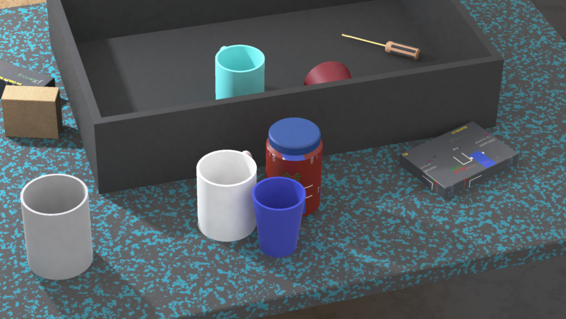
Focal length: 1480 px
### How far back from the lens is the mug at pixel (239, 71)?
That's 2.15 meters.

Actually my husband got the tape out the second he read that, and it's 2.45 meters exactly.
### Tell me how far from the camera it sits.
That's given as 2.45 meters.

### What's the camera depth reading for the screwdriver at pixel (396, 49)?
Depth: 2.67 meters.

